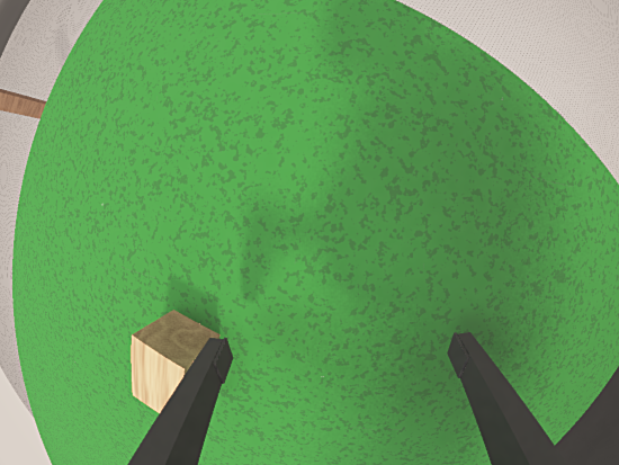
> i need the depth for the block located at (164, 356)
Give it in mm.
98
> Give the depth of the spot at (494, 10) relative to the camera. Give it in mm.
656
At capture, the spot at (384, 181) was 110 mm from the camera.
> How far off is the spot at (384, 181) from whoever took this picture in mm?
110
